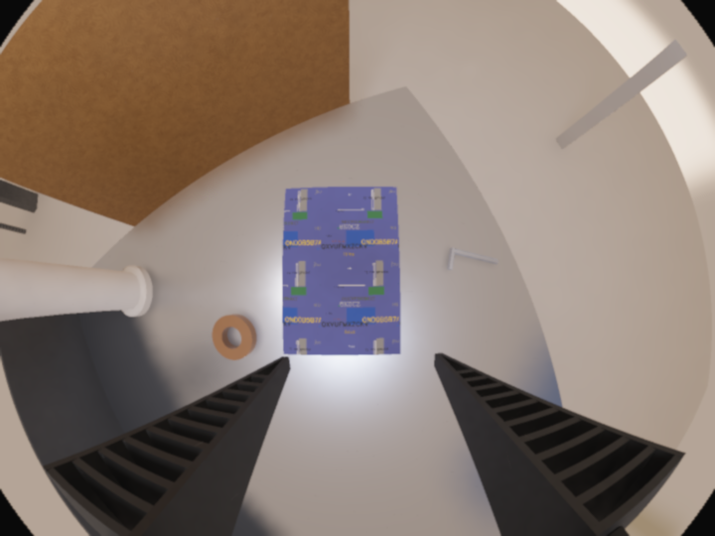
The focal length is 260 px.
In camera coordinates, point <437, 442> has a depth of 33.8 cm.
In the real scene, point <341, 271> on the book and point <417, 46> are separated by 170.2 cm, point to point.
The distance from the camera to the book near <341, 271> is 34.9 cm.
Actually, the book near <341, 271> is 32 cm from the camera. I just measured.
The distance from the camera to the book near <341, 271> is 32 cm.
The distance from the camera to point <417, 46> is 110.5 cm.
